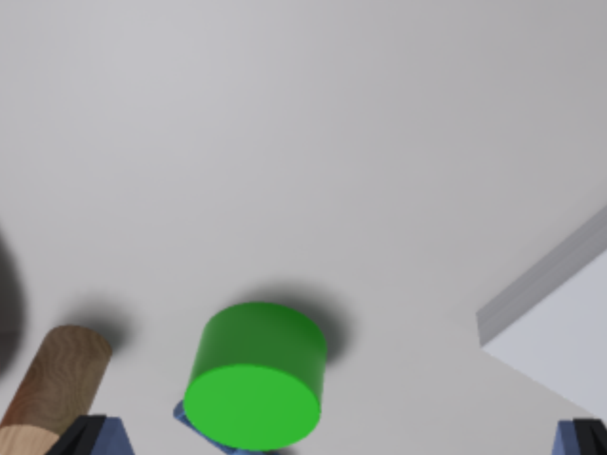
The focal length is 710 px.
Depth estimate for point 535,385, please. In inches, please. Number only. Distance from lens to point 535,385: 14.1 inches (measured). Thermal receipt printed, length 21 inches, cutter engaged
14.1
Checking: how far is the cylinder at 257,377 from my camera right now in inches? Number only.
12.2
